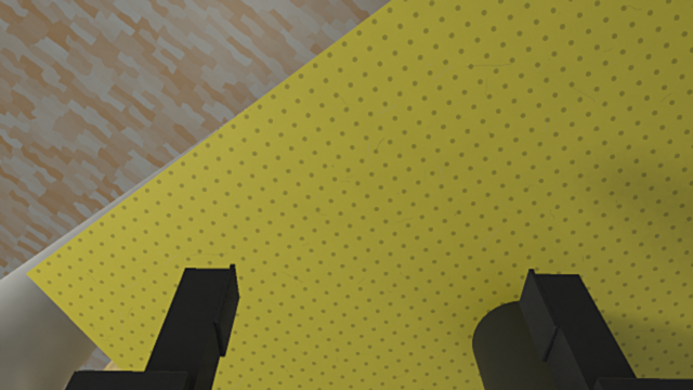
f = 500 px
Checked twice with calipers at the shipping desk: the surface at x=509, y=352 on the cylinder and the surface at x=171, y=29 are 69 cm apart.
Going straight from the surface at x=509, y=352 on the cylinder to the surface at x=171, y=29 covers 69 cm.
